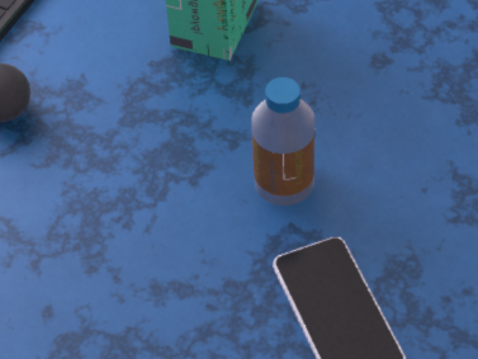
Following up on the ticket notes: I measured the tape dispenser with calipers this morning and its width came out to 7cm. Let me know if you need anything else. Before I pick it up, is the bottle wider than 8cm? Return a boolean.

False

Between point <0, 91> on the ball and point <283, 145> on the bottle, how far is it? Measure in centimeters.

29

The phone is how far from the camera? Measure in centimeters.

115

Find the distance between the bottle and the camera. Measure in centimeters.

116

